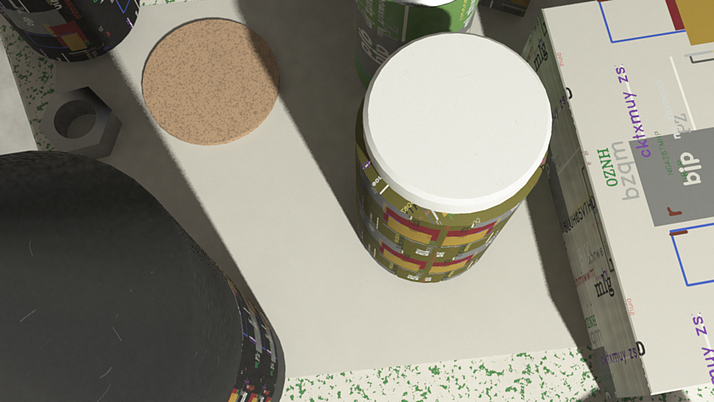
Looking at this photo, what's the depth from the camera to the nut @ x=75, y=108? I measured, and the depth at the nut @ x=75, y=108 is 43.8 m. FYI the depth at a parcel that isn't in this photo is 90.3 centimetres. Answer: Roughly 43.8 centimetres. The 43.8 m figure must have the wrong number or unit.
